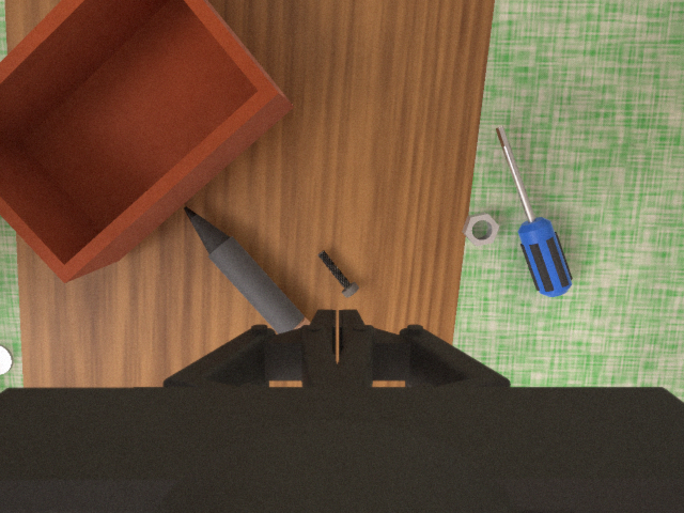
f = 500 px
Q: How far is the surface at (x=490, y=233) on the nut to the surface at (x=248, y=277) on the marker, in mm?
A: 132 millimetres
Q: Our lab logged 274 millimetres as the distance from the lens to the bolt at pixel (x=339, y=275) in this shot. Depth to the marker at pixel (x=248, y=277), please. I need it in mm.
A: 265 millimetres
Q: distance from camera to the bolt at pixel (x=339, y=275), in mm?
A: 274 millimetres
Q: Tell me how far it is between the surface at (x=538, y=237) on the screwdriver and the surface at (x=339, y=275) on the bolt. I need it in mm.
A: 106 millimetres
